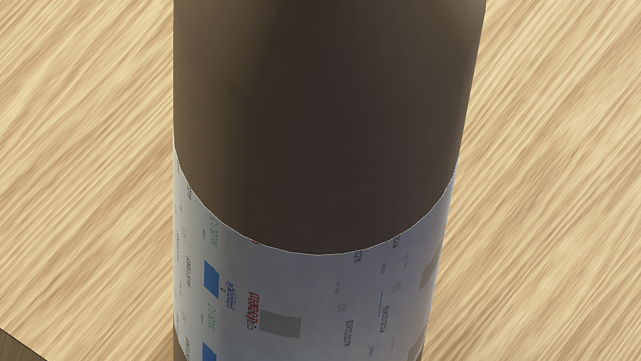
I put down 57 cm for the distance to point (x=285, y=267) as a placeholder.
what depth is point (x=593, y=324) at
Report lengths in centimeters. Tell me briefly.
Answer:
The depth of point (x=593, y=324) is 91.8 cm.
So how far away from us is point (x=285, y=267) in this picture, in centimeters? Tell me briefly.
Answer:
Measured from the camera, point (x=285, y=267) is 75.8 cm away.
